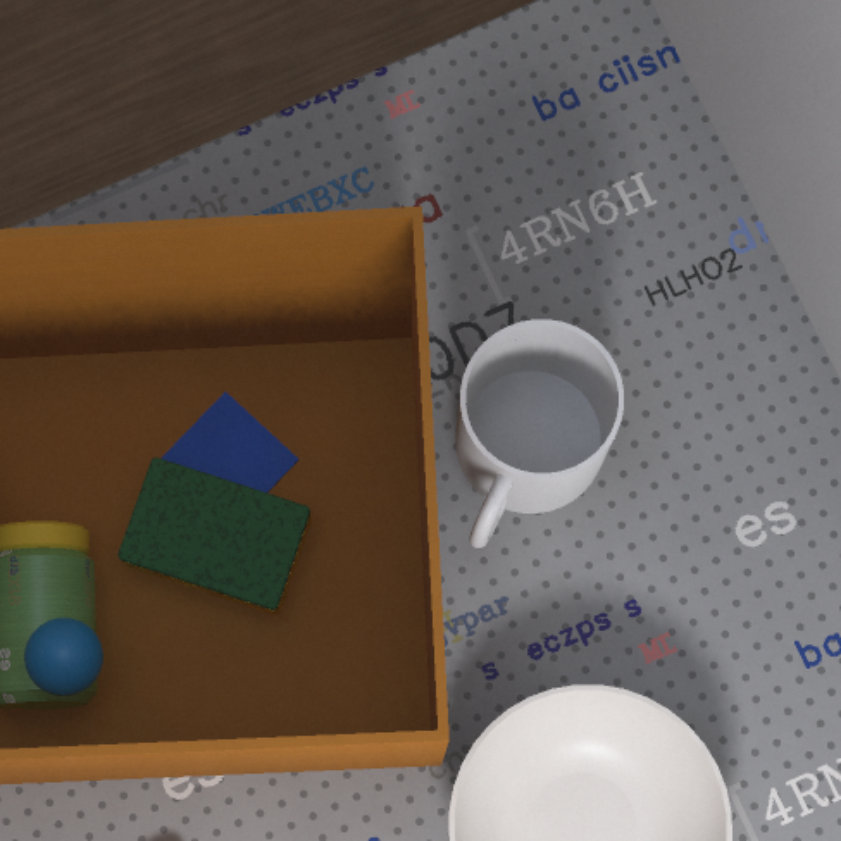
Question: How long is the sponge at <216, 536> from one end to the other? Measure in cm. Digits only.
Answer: 9.9

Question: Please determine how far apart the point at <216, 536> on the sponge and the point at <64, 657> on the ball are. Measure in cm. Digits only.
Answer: 12.7

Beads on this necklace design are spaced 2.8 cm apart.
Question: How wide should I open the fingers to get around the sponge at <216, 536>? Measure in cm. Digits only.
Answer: 6.4

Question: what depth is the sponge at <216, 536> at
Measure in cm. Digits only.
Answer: 111.2

